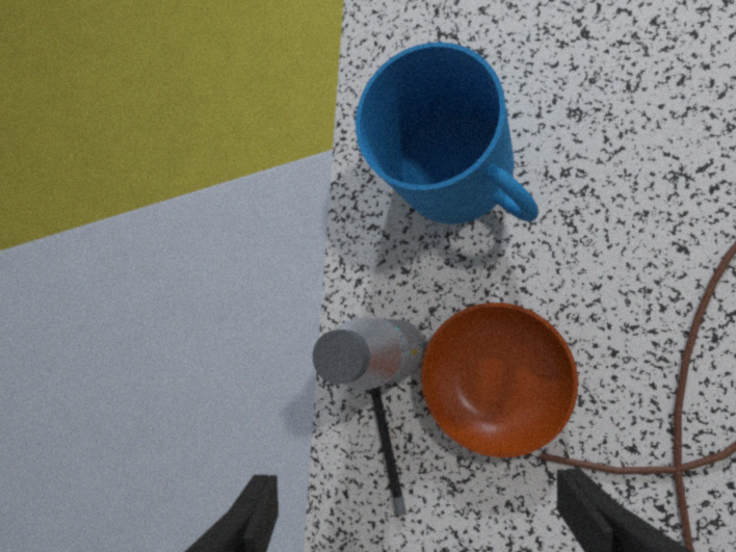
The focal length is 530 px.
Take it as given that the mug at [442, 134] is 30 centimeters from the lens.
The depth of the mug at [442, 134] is 30 centimeters.
